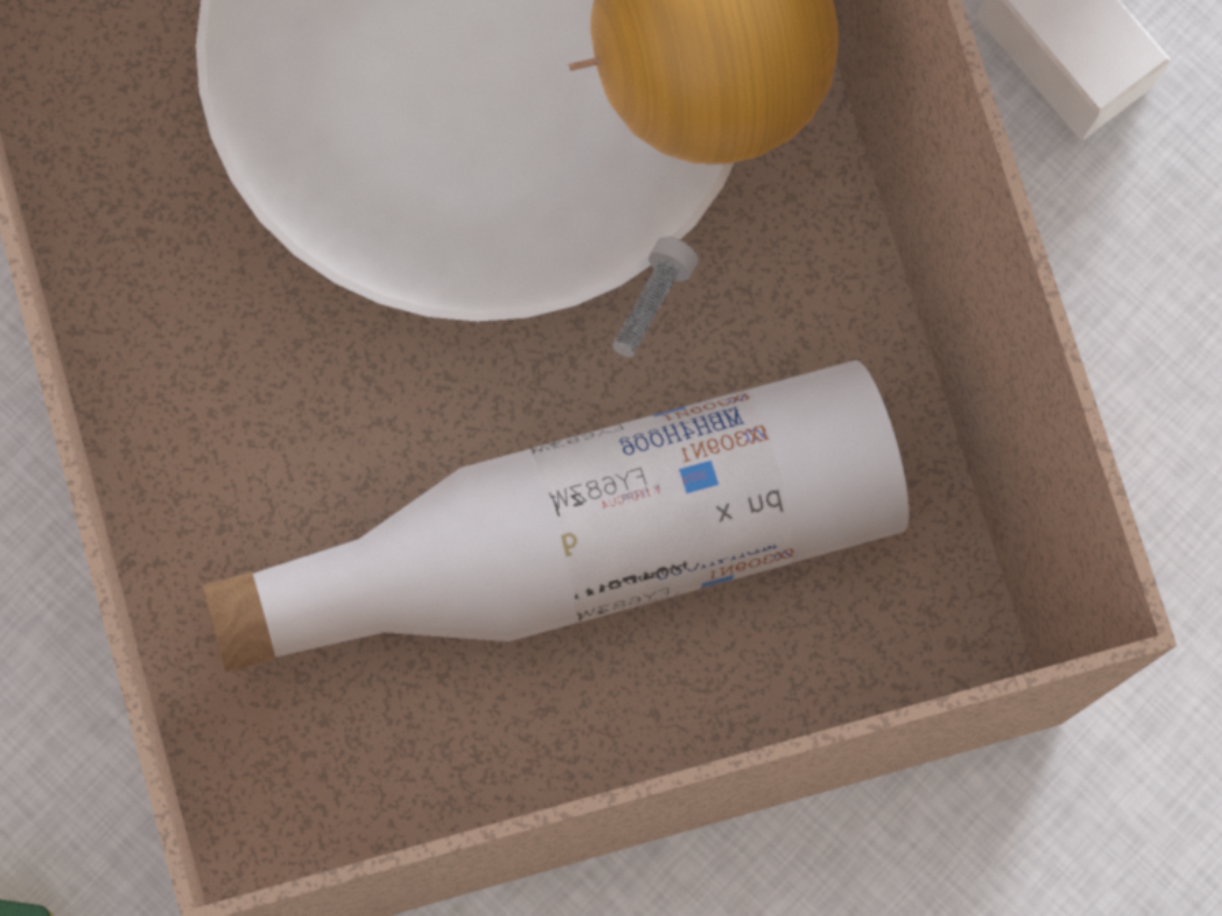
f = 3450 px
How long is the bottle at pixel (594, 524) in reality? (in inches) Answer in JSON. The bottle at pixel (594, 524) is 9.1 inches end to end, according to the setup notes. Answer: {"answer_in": 9.1}
